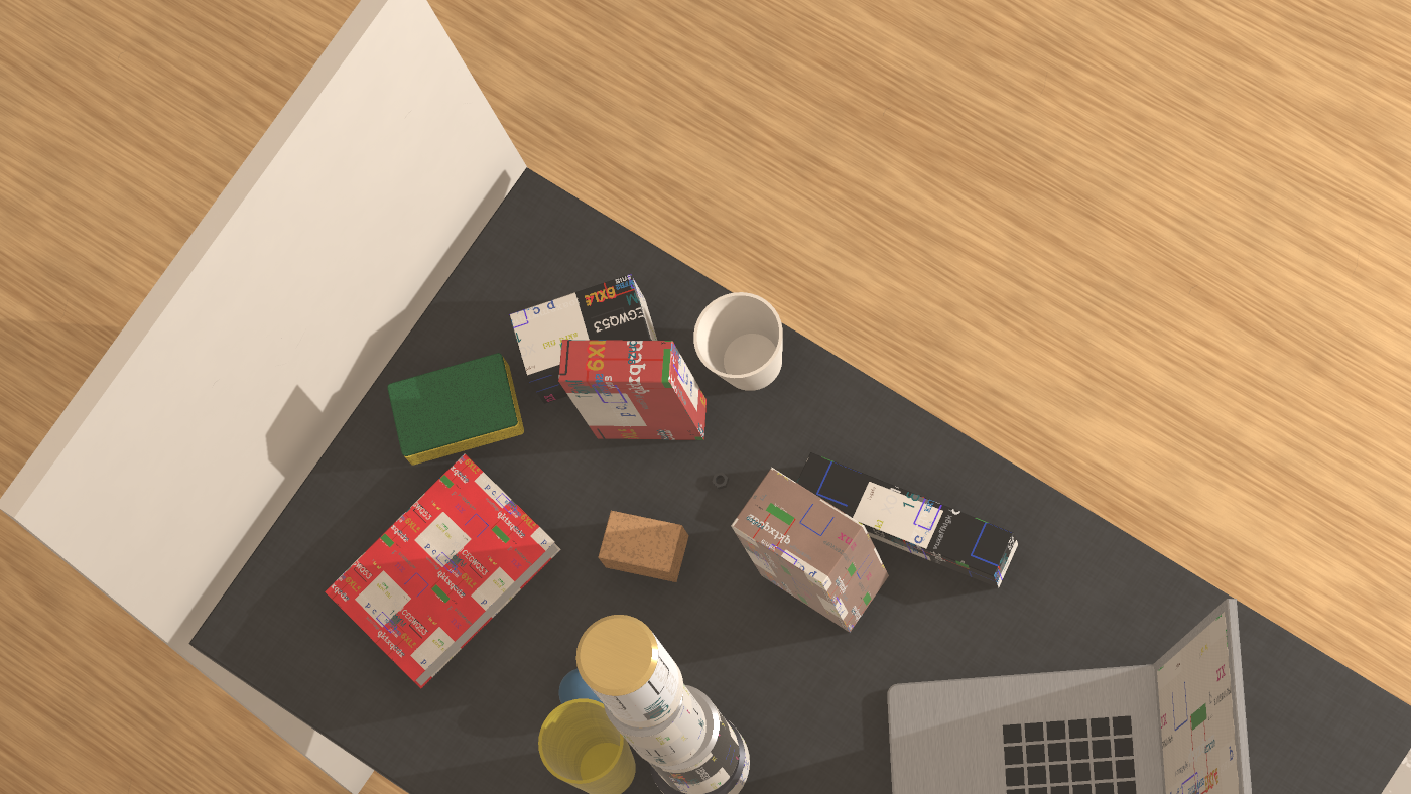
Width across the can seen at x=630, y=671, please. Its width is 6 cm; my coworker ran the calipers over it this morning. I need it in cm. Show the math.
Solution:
Actual size ~ 6.0 cm (given)
No estimate is needed, so the answer is 6.0 cm.
